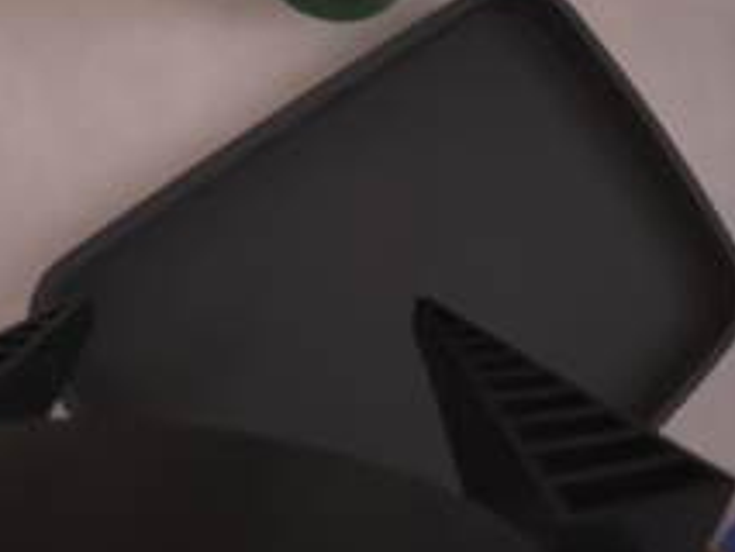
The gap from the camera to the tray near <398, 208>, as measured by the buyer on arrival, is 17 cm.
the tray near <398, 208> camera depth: 17 cm
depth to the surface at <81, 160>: 15.8 cm
